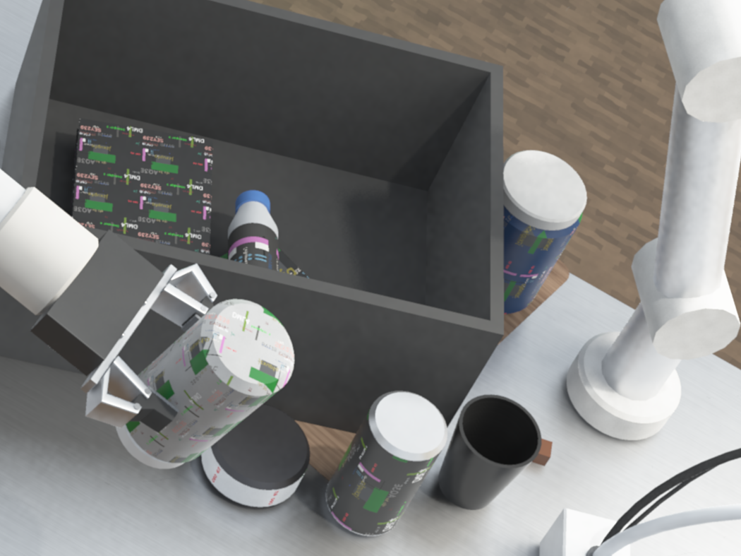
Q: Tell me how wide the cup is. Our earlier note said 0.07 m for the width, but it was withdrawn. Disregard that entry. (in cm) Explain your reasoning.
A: Distance ≈ 207.8 cm
Edges: (456, 424), (512, 480)
Apparent size = √((512 - 456)² + (480 - 424)²) = 79 px
Focal length ≈ 2530 px
Actual size = distance × apparent size / focal length = 207.8 × 79 / 2530 = 6.5 cm
